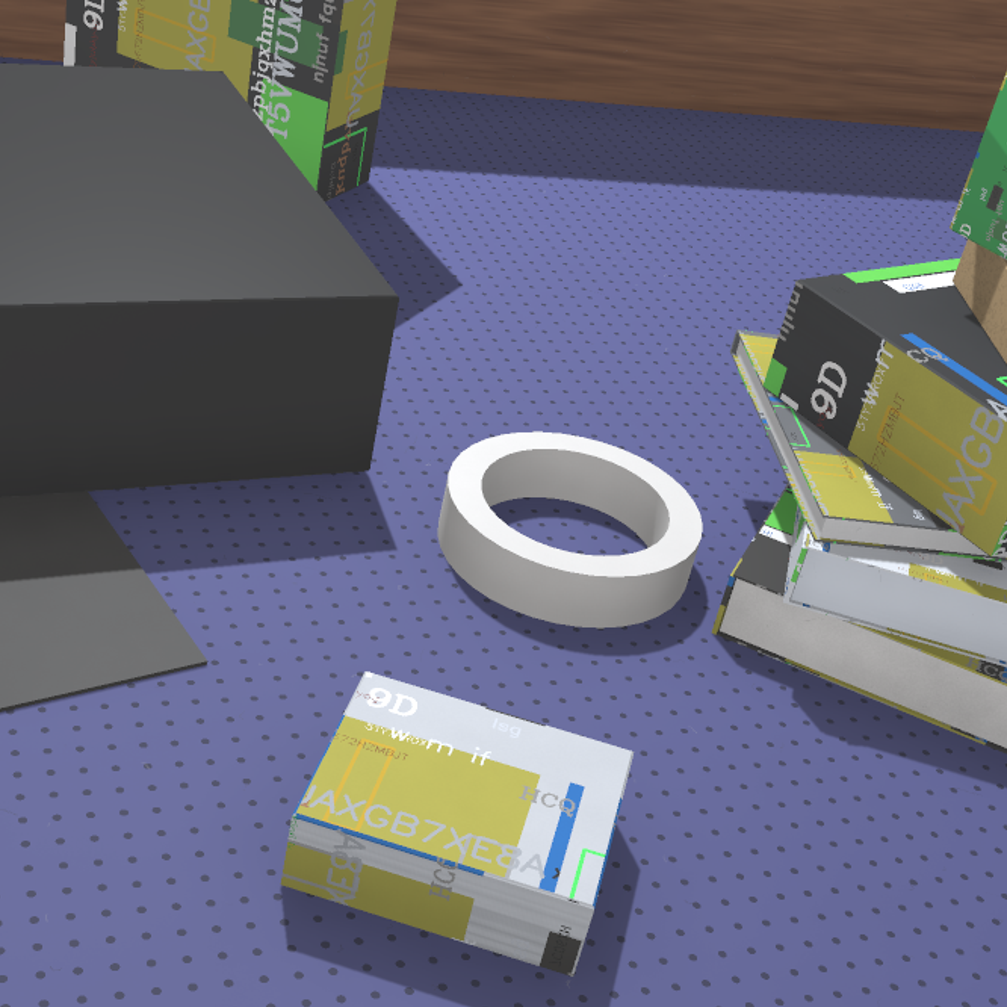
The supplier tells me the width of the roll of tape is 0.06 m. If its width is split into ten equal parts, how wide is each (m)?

0.006 m

